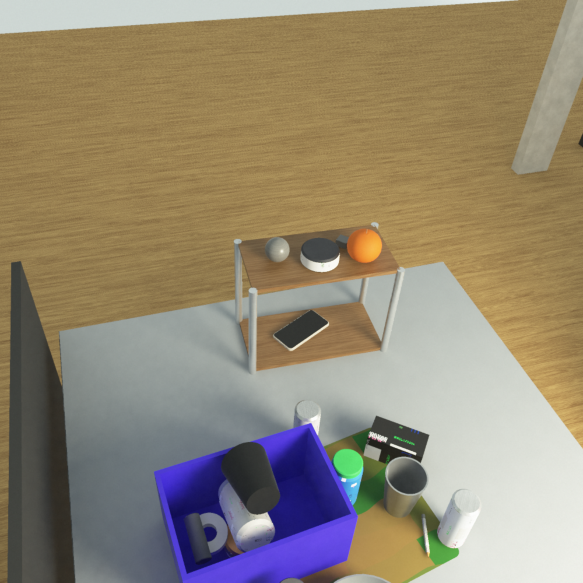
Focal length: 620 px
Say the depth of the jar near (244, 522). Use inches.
41.1 inches
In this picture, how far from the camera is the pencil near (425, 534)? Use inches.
47 inches
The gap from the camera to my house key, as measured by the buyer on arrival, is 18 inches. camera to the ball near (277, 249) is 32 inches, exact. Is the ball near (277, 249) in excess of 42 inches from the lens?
no
